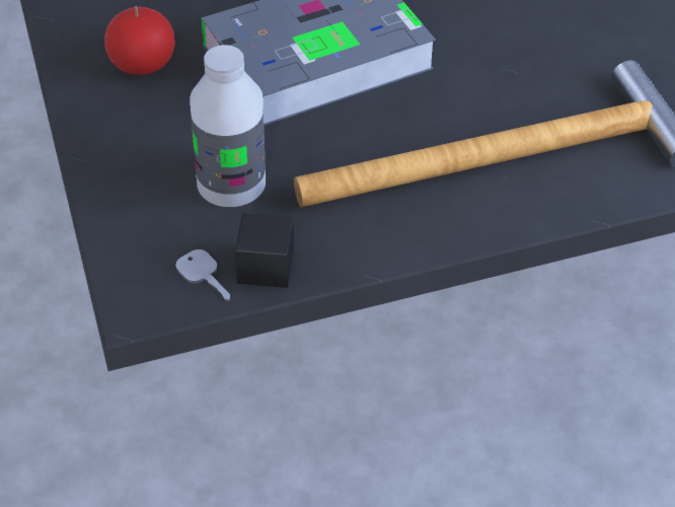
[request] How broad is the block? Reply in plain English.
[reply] My estimate is 0.043 metres.
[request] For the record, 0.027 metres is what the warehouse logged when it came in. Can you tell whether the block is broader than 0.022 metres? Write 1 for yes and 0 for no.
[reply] 1
